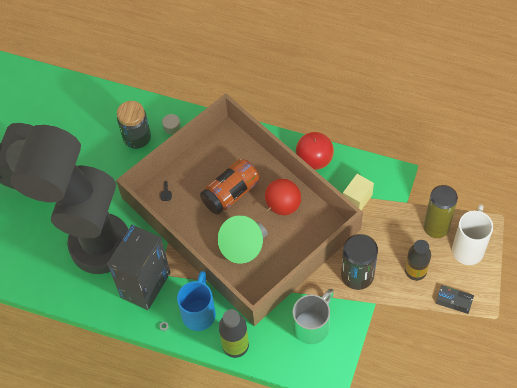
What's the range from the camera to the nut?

6.5 feet

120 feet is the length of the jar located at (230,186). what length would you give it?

Roughly 0.4 feet. The 120 feet figure must have the wrong number or unit.

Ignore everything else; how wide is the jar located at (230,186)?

0.2 feet

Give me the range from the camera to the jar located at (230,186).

6.8 feet

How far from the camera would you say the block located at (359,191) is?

6.8 feet

